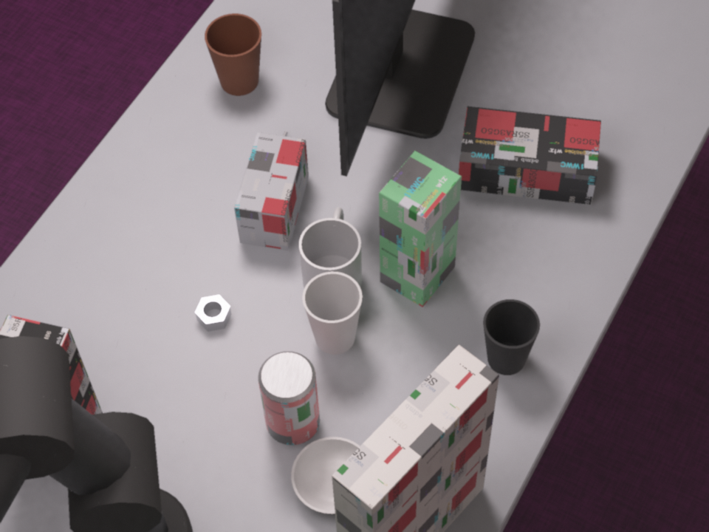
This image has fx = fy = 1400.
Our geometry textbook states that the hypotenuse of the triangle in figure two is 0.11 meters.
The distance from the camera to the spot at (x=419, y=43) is 2 meters.
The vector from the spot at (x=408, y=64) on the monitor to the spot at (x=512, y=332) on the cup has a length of 0.5 meters.
